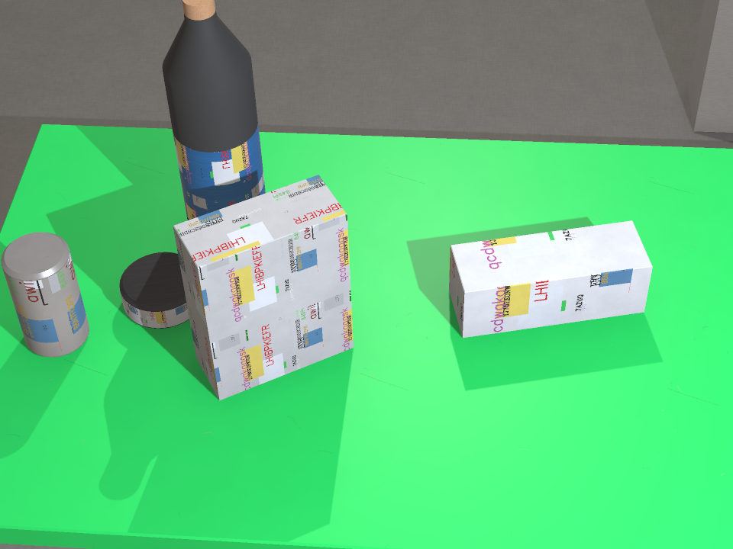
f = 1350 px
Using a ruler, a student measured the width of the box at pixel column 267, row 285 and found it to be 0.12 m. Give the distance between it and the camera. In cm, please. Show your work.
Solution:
True size ≈ 12.0 cm (your figure)
Opposite edges: (189, 315), (349, 259)
Apparent size = √((349 − 189)² + (315 − 259)²) = 170 px
Depth = focal length × true size / apparent size = 1350 × 12.0 / 170 = 95.3 cm
